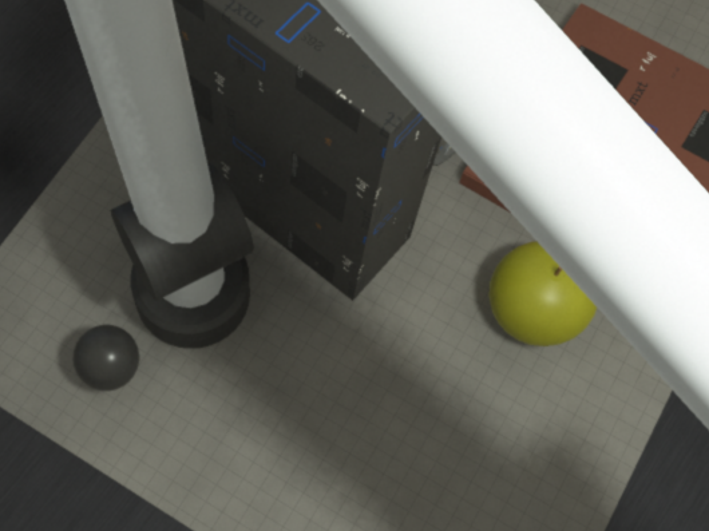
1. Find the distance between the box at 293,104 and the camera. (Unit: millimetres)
It's 505mm away.
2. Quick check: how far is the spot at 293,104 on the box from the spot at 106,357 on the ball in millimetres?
~191mm
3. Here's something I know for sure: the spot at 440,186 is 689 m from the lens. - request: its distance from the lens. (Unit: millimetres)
Roughly 689mm. The 689 m figure must have the wrong number or unit.
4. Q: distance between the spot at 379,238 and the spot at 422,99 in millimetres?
Looks like 314mm.
